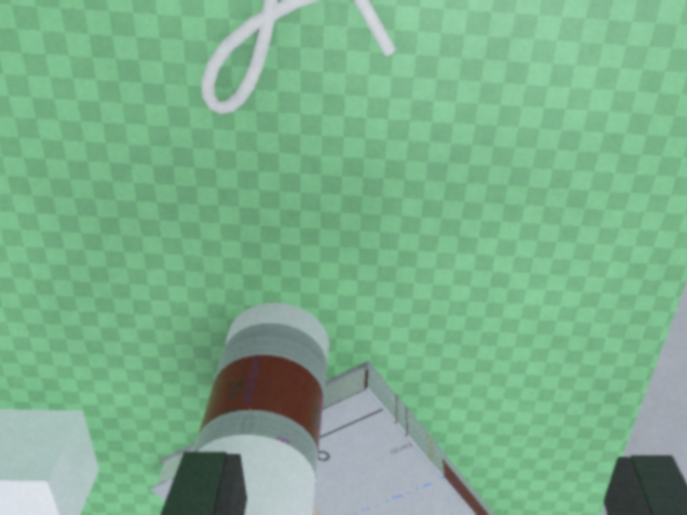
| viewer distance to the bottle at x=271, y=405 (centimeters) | 26.4 |
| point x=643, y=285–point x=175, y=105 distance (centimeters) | 21.4 |
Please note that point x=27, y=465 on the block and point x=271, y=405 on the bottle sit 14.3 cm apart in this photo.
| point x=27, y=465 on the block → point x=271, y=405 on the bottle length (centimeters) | 14.3 |
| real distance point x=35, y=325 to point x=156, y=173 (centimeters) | 10.5 |
